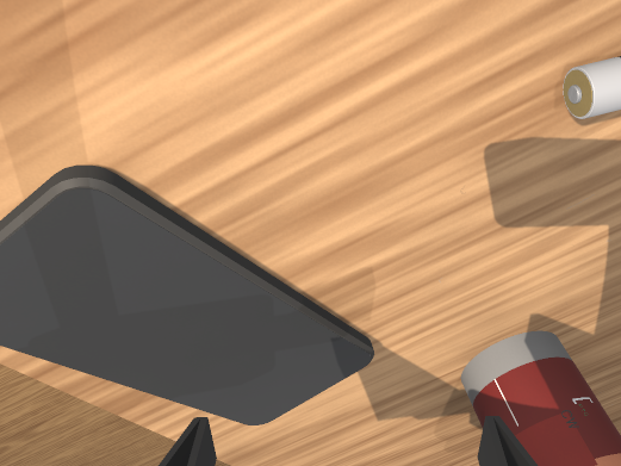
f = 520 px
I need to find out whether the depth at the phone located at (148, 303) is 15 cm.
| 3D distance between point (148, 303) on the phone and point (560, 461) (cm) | 18 |
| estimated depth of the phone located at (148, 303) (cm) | 16 |
